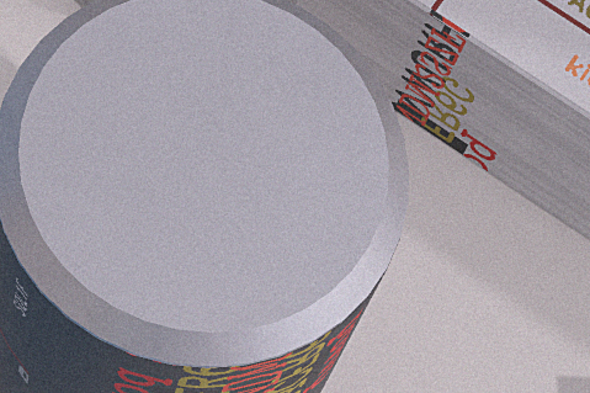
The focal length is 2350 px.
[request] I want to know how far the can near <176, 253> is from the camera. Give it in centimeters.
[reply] 35.9 cm.
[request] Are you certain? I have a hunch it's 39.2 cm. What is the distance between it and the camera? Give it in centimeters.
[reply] 35.9 cm.
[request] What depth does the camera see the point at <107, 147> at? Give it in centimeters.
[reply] 36.3 cm.
